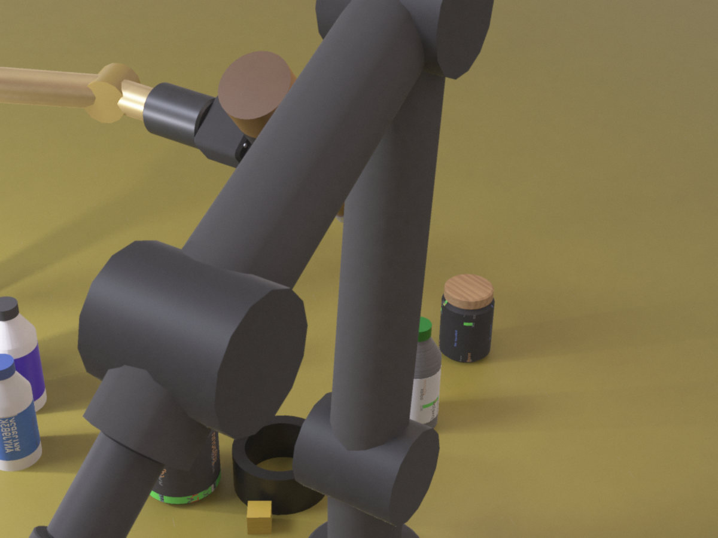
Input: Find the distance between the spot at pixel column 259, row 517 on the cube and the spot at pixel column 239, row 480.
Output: Somewhere around 2.2 in.
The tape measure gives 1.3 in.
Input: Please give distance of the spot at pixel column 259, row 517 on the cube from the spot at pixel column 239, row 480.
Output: It's 1.3 in, as stated.
